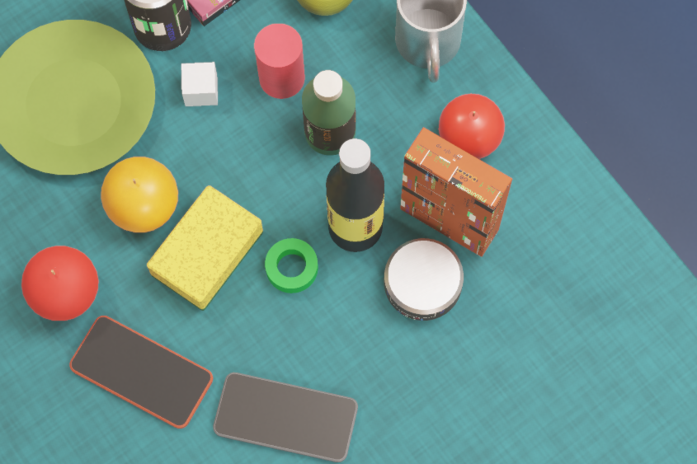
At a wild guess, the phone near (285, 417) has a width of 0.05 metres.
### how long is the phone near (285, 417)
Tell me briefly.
around 0.14 metres

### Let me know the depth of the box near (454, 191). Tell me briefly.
Somewhere near 1.65 metres.

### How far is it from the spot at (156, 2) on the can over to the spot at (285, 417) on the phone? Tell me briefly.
Approximately 0.46 metres.

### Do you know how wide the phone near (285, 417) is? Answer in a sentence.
I'd say 0.07 metres.

